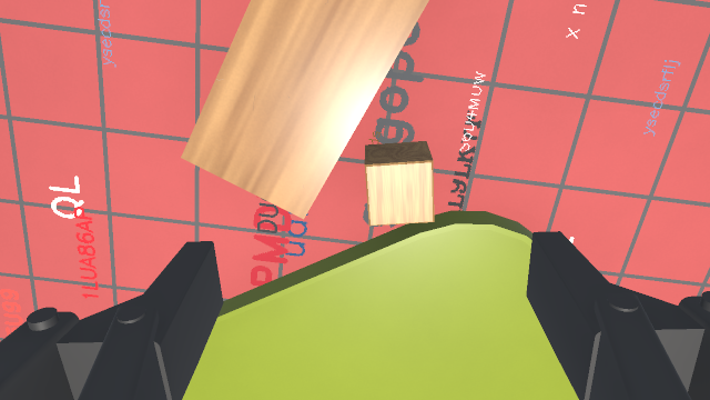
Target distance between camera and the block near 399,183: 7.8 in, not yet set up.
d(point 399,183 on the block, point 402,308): 2.7 in
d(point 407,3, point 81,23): 4.6 in
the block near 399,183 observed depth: 7.2 in
